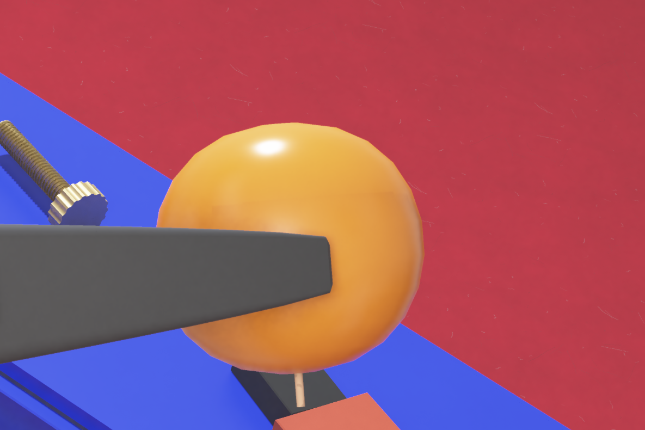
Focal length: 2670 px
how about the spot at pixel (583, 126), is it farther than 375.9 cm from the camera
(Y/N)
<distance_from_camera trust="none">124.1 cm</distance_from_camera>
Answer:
N.
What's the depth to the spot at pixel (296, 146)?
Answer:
About 76.6 cm.
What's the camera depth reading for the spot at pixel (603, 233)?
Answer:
About 281 cm.
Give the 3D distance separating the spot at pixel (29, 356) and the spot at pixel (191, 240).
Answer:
About 5.7 cm.
